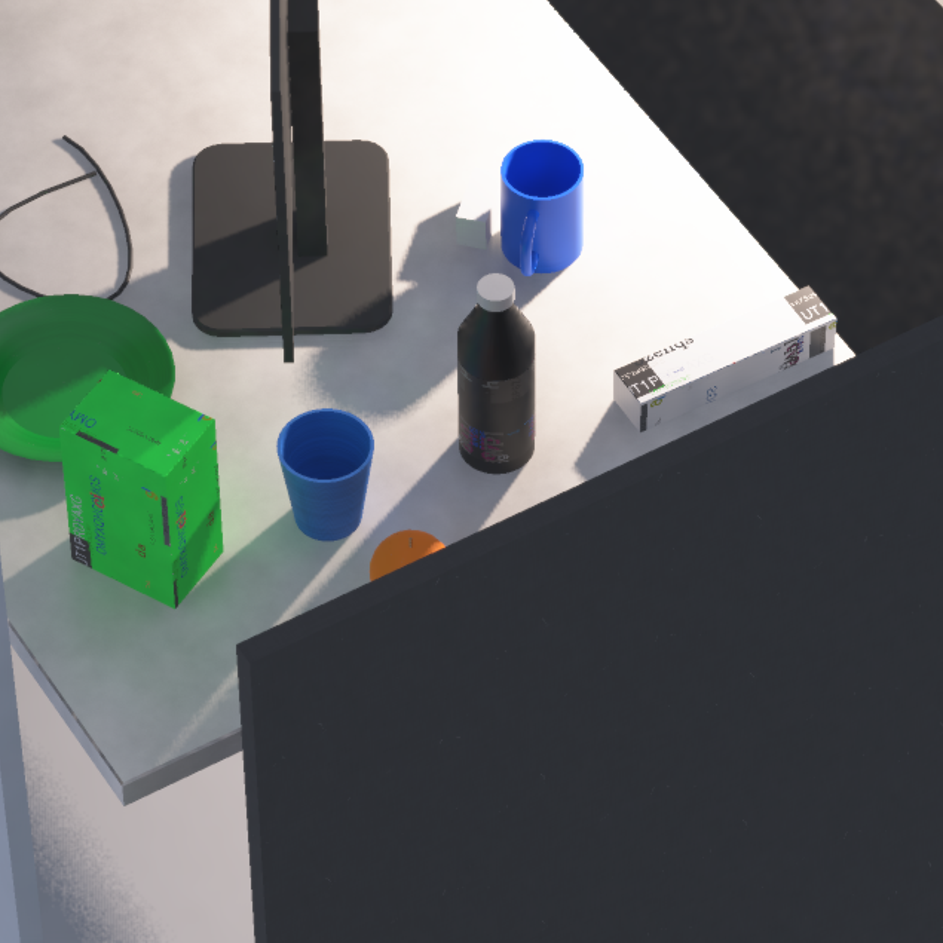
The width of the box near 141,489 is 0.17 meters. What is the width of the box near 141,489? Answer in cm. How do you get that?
Physical size = 17.0 cm, as given
Answer: 17.0 cm
